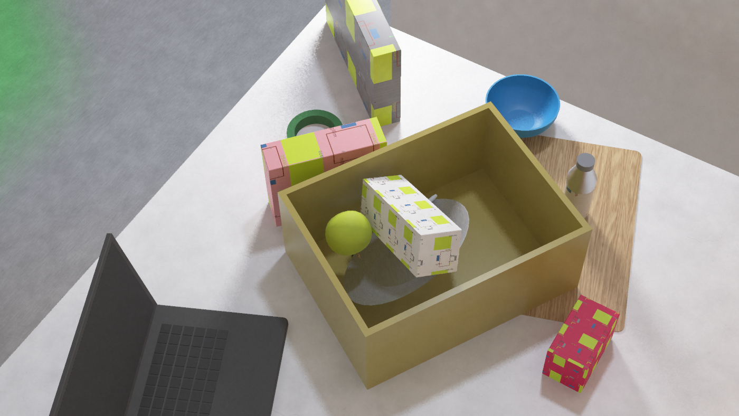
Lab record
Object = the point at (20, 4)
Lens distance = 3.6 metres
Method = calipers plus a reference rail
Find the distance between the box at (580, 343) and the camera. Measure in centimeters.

172 centimeters

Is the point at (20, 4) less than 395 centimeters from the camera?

yep

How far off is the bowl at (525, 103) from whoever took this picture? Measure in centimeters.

209 centimeters

